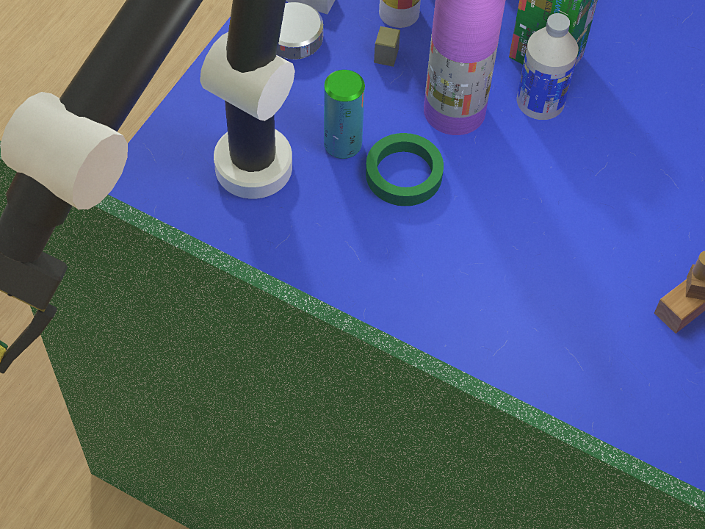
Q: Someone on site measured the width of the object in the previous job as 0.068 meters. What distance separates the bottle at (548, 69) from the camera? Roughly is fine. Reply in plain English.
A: The distance from the camera to the bottle at (548, 69) is 1.8 meters.
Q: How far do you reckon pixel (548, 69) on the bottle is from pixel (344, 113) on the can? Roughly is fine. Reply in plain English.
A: Taking depth into account, pixel (548, 69) on the bottle and pixel (344, 113) on the can are 0.3 meters apart.
